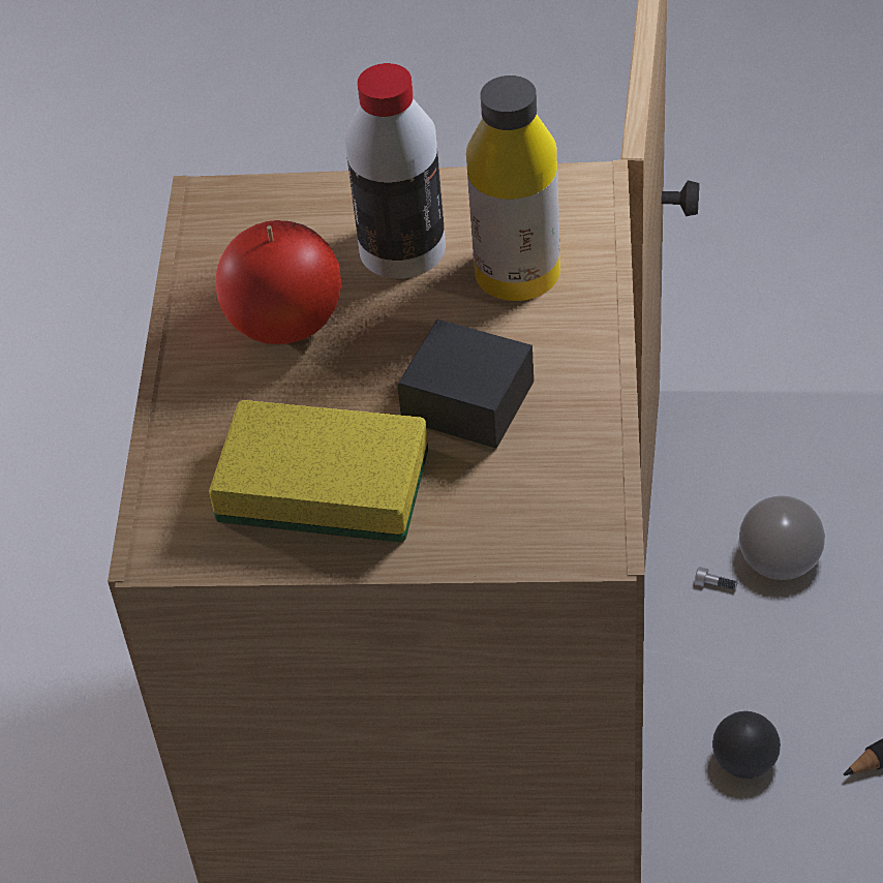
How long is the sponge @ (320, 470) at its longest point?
Approximately 108 millimeters
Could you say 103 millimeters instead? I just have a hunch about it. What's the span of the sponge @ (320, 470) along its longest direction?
Approximately 108 millimeters
